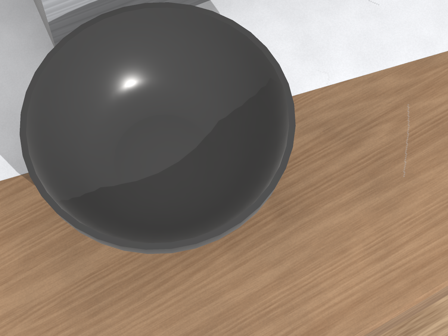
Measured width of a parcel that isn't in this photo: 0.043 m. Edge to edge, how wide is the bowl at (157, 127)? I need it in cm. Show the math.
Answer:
Distance from the camera ≈ 47.4 cm
Opposite edges: (65, 220), (251, 33)
Apparent span = √((251 − 65)² + (220 − 33)²) = 264 px
Focal length ≈ 1030 px
True span = distance from the camera × apparent span / focal length = 47.4 × 264 / 1030 = 12.1 cm
